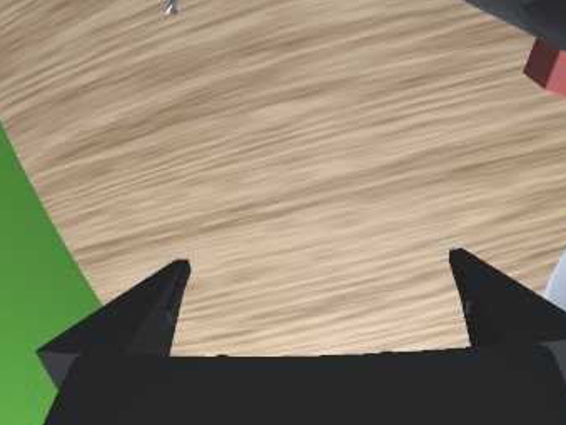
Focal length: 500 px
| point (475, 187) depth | 274 millimetres |
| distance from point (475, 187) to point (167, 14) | 196 millimetres |
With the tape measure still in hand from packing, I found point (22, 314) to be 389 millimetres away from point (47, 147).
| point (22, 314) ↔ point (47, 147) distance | 389 millimetres |
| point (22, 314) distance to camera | 581 millimetres |
